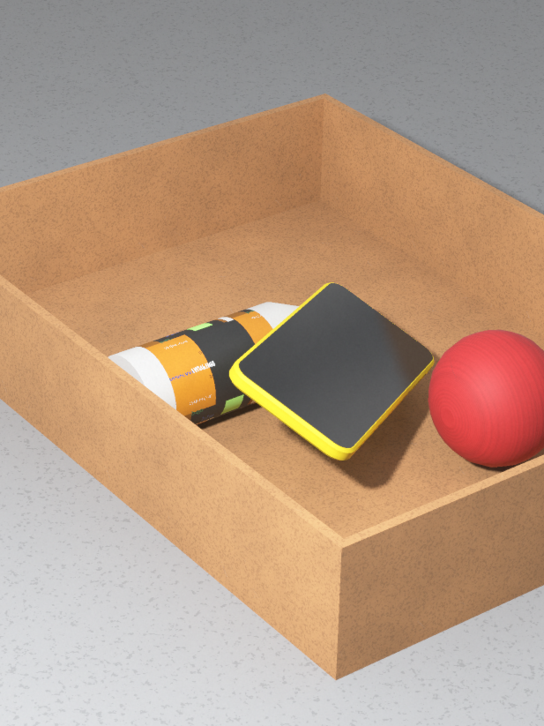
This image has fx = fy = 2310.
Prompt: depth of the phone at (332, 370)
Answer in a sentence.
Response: Its depth is about 121.2 cm.

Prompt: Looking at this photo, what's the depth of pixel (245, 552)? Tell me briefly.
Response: 111.1 cm or so.

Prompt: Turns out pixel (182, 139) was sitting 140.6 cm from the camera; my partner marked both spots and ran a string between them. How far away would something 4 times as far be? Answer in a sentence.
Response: That would be 562.4 cm.

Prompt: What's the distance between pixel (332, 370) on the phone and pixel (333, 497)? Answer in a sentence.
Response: I get 6.7 cm.

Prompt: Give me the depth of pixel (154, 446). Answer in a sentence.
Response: That's 115.5 cm.

